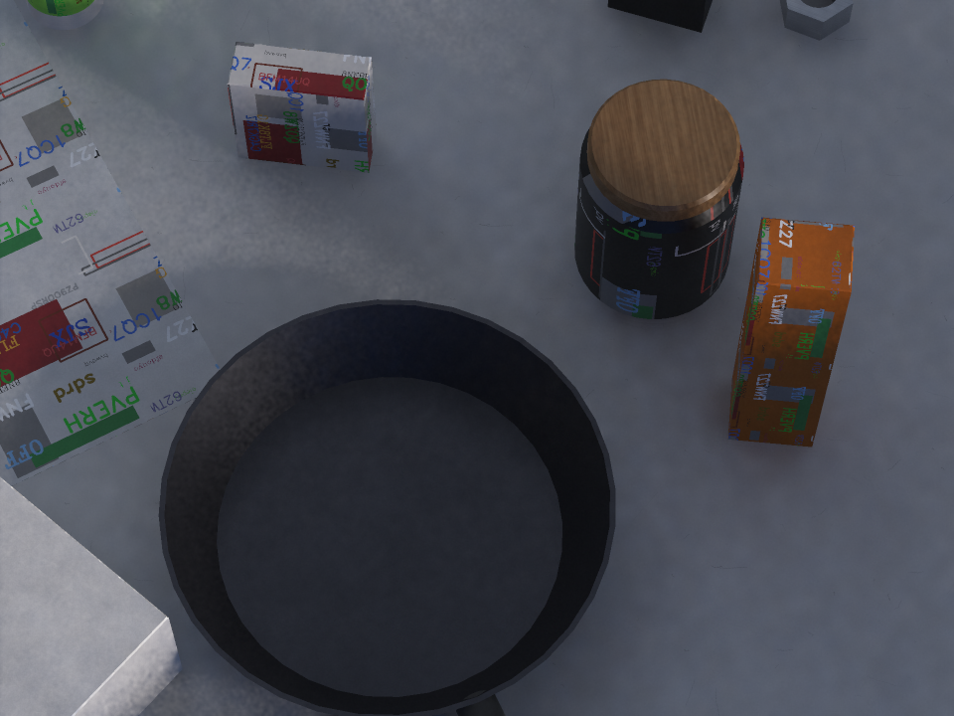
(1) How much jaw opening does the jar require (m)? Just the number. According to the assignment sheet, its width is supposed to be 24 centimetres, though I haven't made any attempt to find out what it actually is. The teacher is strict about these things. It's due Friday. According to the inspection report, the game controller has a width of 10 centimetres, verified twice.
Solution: 0.09
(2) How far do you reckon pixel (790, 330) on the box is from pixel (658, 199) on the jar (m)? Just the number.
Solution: 0.1
